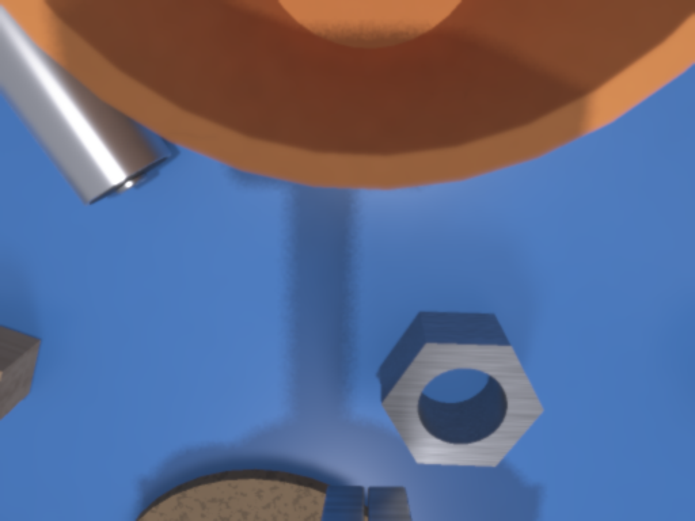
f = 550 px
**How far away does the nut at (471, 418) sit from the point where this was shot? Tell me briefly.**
Looks like 136 mm.

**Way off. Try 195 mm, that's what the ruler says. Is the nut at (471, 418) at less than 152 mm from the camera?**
no

